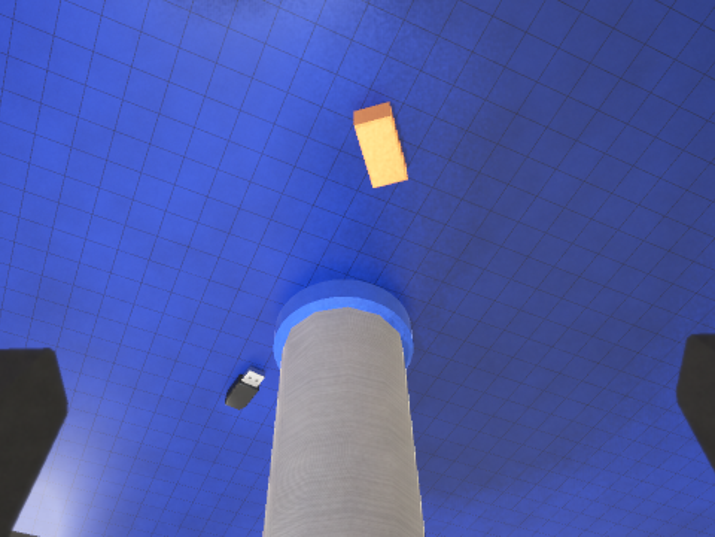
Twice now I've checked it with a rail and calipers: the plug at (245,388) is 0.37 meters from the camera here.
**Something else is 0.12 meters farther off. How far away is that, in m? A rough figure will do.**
0.49 meters

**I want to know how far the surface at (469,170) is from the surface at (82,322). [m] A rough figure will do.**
0.21 meters

